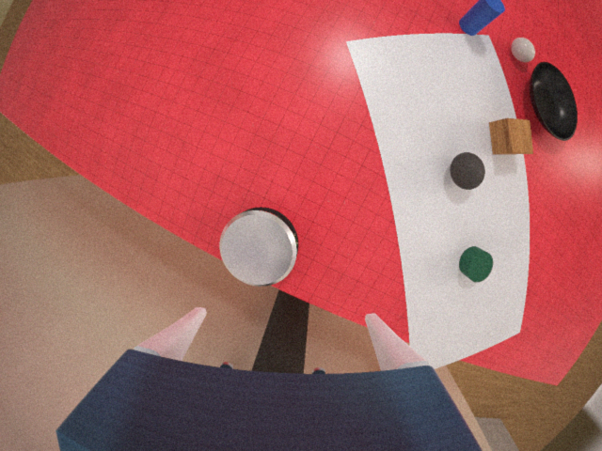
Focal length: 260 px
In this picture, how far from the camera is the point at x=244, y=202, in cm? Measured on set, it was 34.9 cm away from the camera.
34.9

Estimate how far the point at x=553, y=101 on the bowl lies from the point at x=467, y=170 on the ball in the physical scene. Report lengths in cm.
30.1

